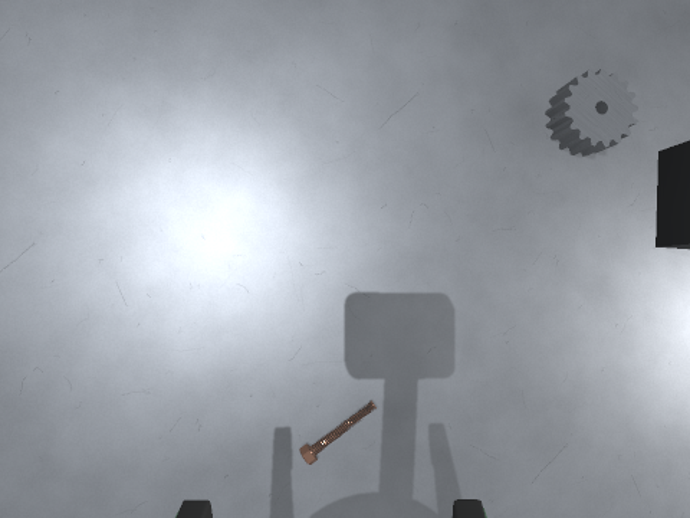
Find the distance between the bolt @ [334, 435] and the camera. 0.232 m
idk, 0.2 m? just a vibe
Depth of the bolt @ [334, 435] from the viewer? 0.232 m
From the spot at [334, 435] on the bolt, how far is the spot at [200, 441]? 0.059 m
